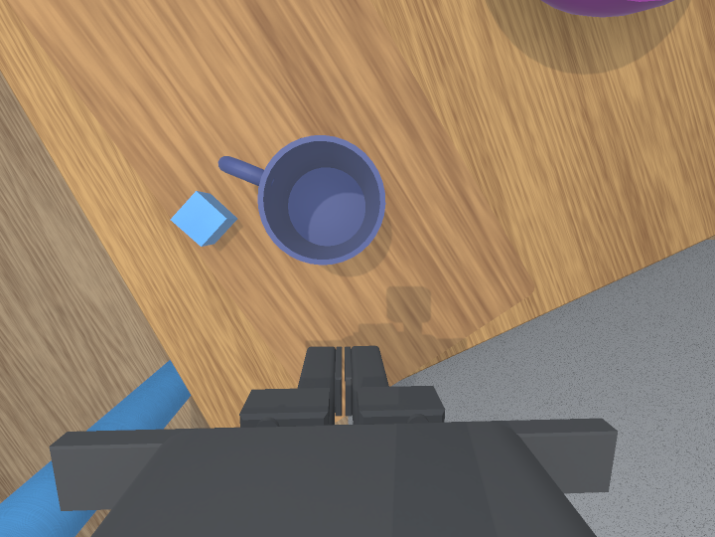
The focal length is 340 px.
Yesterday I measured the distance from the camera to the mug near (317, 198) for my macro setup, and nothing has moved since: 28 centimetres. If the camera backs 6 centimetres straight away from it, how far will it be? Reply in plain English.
That would be 34 centimetres.

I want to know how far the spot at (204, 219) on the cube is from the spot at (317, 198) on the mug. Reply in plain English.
In the real scene, the spot at (204, 219) on the cube and the spot at (317, 198) on the mug are separated by 8.8 centimetres, point to point.

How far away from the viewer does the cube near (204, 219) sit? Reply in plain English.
The distance from the camera to the cube near (204, 219) is 25.3 centimetres.

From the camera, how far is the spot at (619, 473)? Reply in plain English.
The z-distance from the camera to the spot at (619, 473) is 48.2 centimetres.

